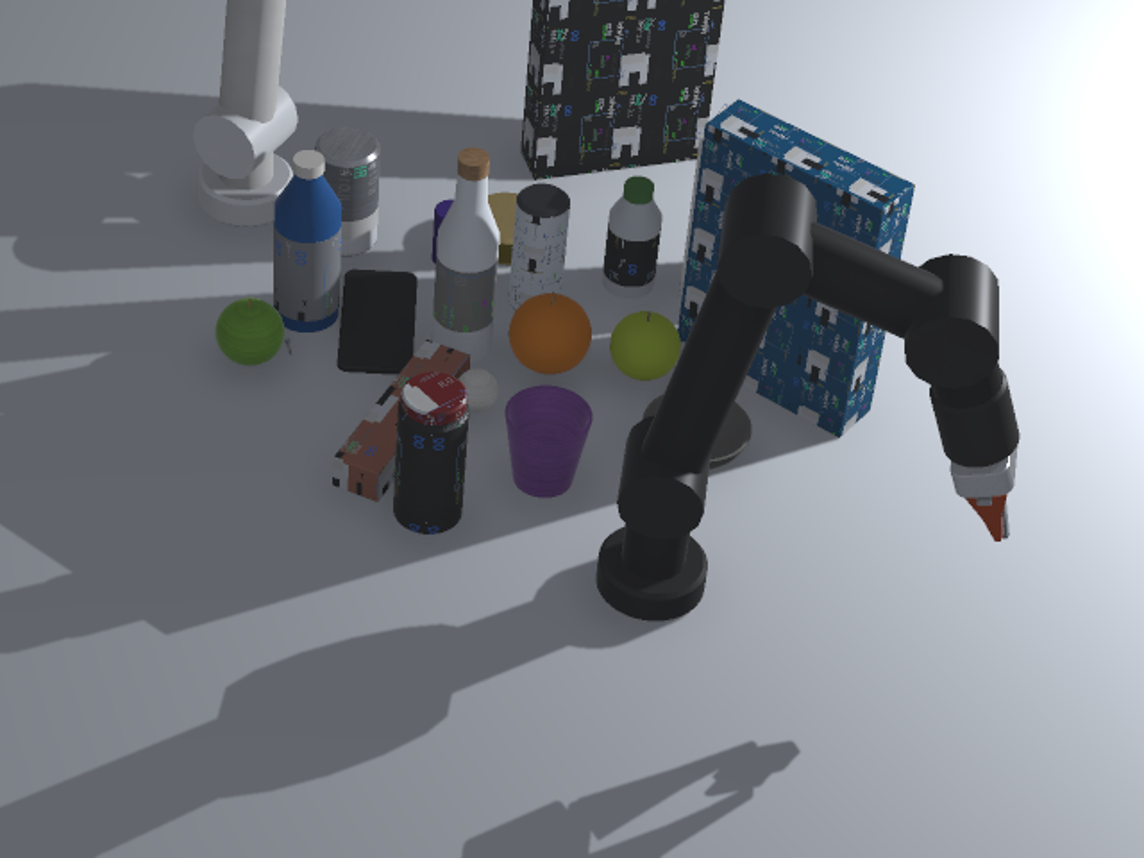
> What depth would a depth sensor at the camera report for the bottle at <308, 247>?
2.72 m
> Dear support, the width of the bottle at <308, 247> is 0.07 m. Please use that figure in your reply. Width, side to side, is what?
0.07 m
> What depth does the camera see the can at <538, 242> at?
2.99 m
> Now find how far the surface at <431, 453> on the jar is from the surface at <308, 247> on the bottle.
0.34 m
